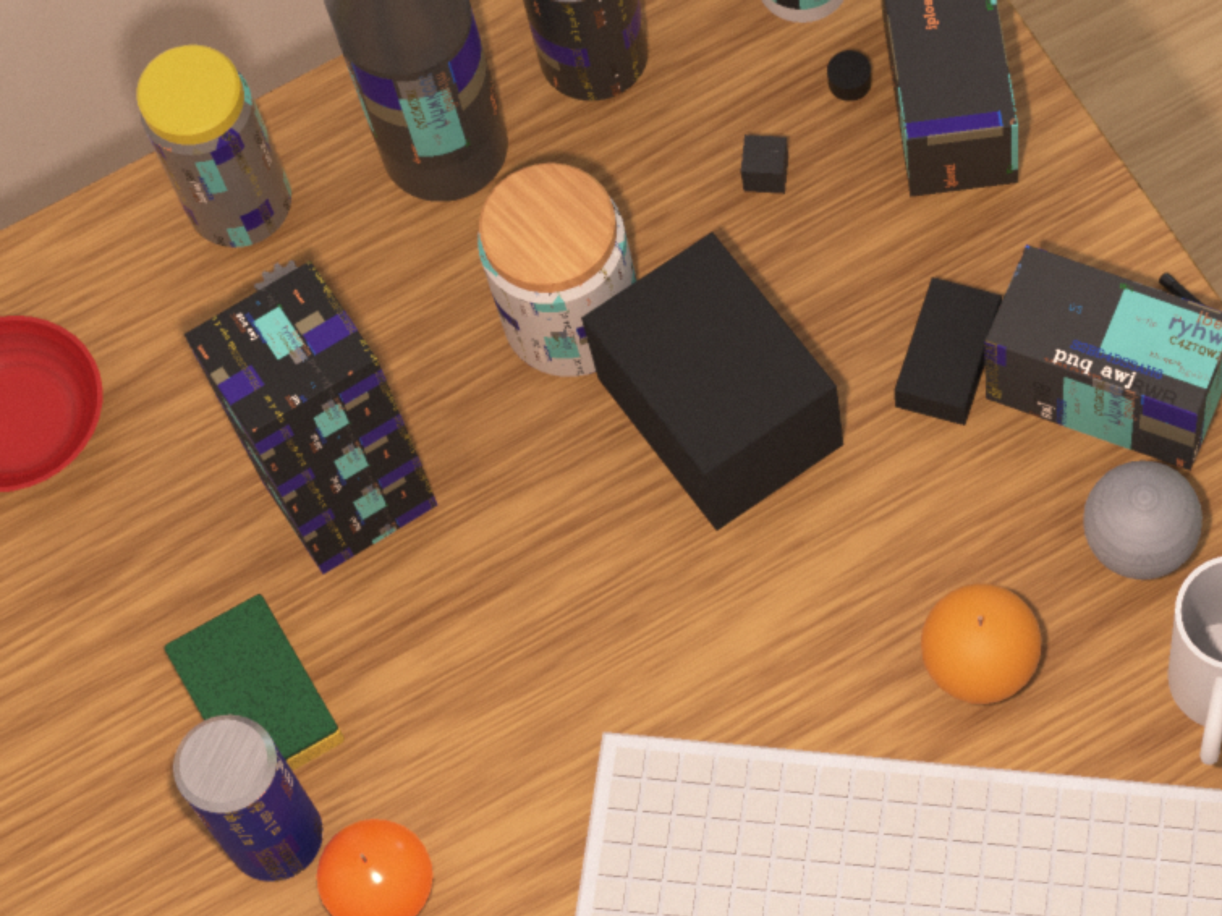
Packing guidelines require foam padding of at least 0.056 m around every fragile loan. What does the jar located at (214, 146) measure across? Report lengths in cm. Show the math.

Depth ~ 190.5 cm
Edges: (166, 169), (261, 121)
Size in the image = sqrt((261 - 166)**2 + (169 - 121)**2) = 106 px
Focal length ~ 3400 px
Actual size = depth * size in the image / focal length = 190.5 * 106 / 3400 = 5.9 cm
